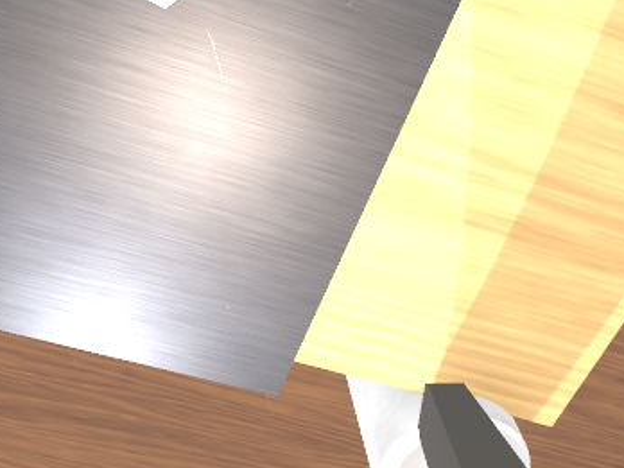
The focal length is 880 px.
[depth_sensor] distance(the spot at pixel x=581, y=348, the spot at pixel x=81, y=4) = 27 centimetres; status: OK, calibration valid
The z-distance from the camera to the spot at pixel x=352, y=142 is 35 centimetres.
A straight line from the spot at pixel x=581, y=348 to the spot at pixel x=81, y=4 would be 27 centimetres long.
